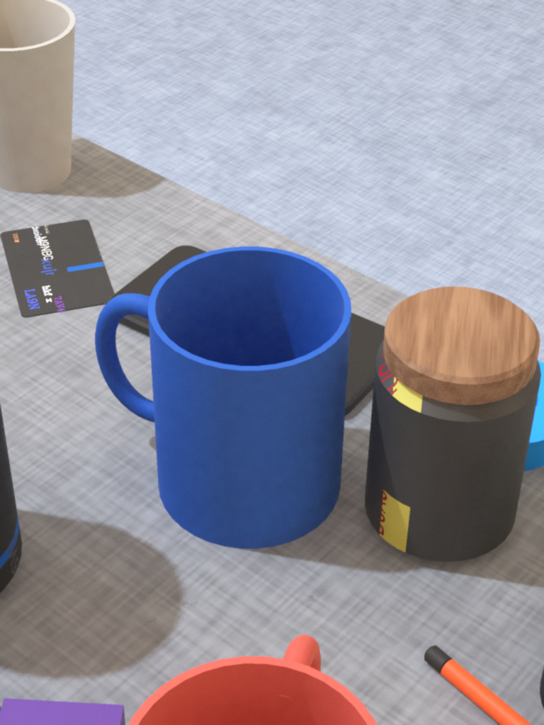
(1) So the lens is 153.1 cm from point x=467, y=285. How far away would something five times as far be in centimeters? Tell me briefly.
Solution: Going by the figure you gave, it's 765.5 cm.
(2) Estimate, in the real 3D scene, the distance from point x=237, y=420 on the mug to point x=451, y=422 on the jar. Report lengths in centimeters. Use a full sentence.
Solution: The direct distance between point x=237, y=420 on the mug and point x=451, y=422 on the jar works out to 7.1 cm.
